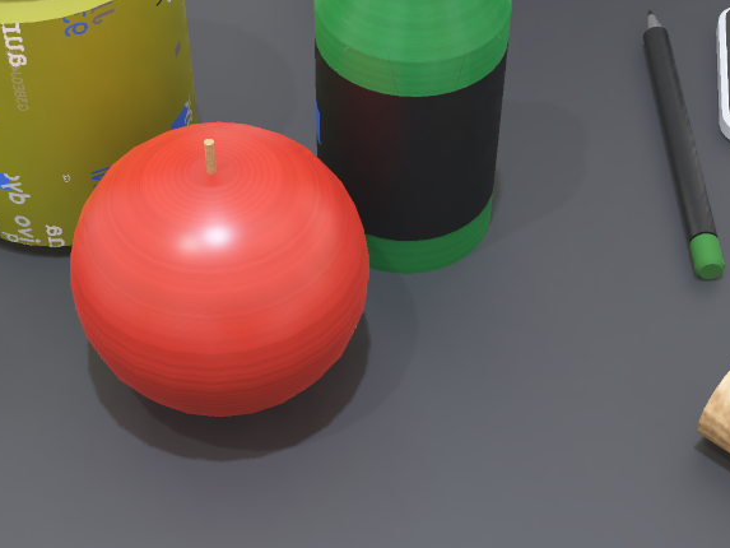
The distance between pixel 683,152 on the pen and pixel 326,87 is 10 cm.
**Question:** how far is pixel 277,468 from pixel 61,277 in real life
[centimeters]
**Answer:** 7.5

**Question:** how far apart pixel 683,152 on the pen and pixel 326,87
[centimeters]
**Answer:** 10

